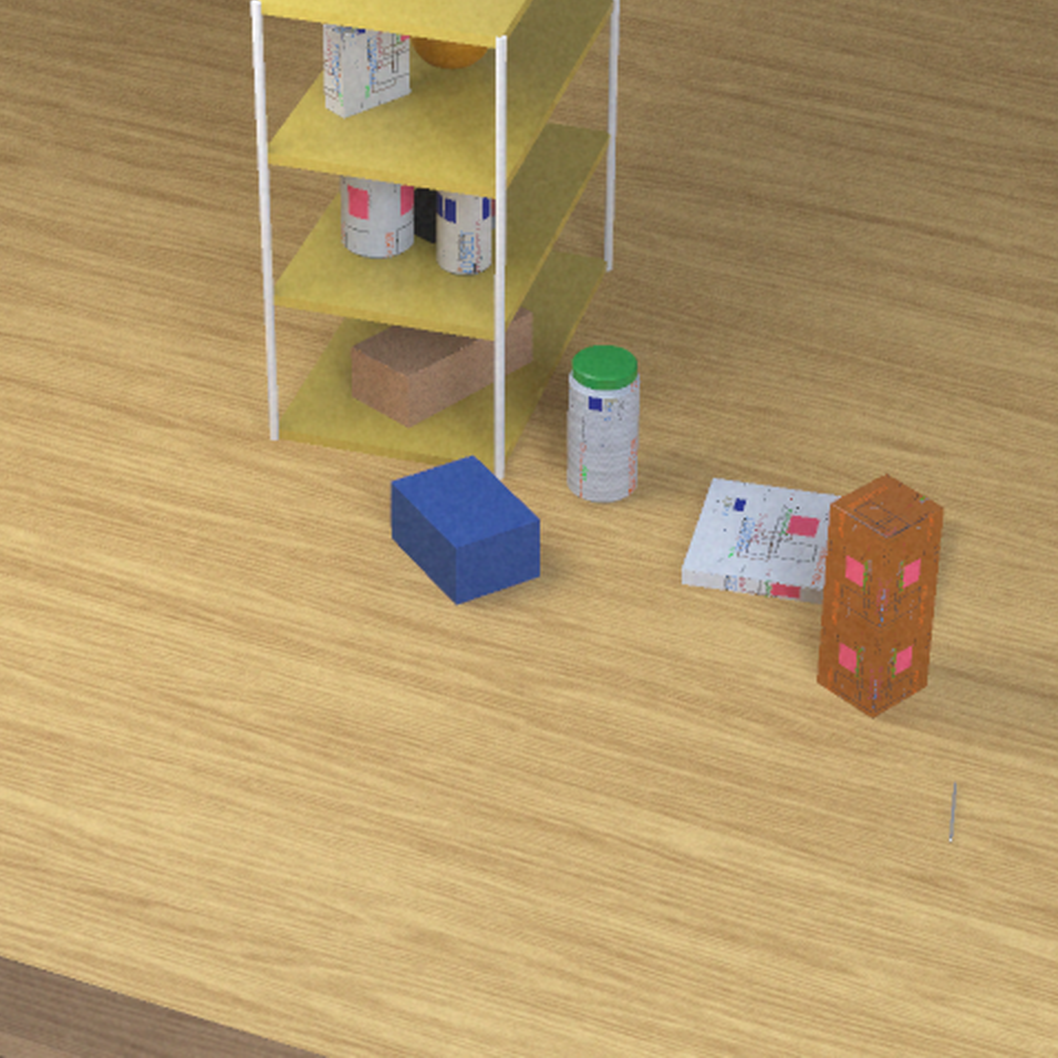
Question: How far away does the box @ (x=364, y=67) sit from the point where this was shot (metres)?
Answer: About 3.2 meters

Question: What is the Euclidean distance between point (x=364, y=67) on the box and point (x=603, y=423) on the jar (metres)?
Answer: About 0.41 meters

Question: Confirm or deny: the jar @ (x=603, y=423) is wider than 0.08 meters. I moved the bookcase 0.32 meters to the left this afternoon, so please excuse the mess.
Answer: No

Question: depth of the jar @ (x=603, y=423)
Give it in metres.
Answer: About 3.2 meters

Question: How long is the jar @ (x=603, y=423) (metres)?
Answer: About 0.15 meters

